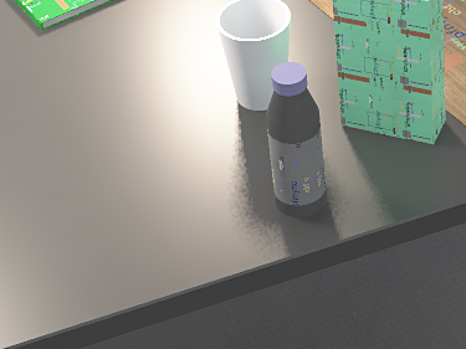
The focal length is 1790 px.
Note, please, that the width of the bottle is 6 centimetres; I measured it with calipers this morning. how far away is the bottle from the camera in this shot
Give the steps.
Actual size = 6.0 cm, as given
Edge pixels: (268, 142), (320, 137)
Size in pixels = sqrt((320 - 268)^2 + (142 - 137)^2) = 52 px
Distance from the camera = focal length * actual size / size in pixels = 1790 * 6.0 / 52 = 206.5 cm
